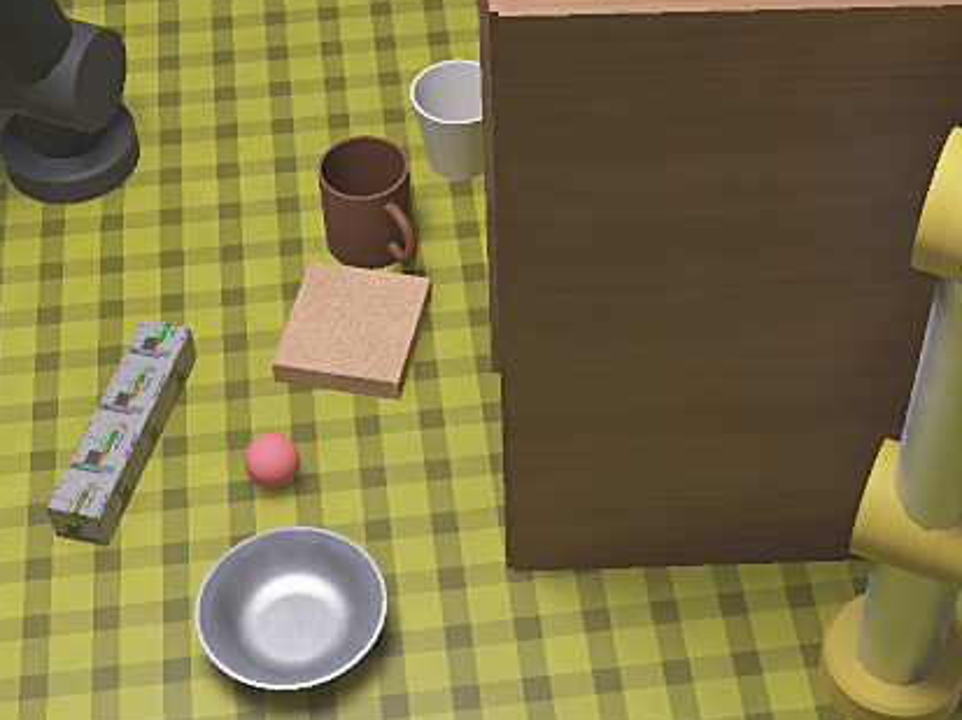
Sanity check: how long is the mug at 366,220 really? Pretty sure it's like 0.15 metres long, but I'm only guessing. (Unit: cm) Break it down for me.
Depth ≈ 162.1 cm
Edges: (359, 136), (375, 270)
Size in the image = √((375 − 359)² + (270 − 136)²) = 135 px
Focal length ≈ 1910 px
Physical size = depth × size in the image / focal length = 162.1 × 135 / 1910 = 11.5 cm
